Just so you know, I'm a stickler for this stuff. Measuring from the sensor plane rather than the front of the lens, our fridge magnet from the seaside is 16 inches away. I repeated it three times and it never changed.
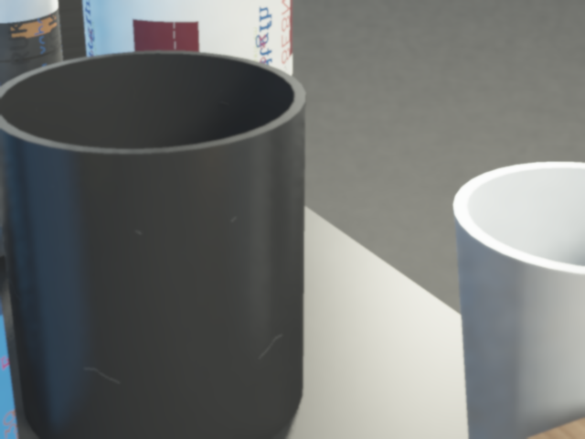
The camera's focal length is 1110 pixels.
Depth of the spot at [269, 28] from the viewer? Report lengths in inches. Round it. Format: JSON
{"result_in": 15}
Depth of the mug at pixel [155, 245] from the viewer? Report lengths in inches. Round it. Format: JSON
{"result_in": 11}
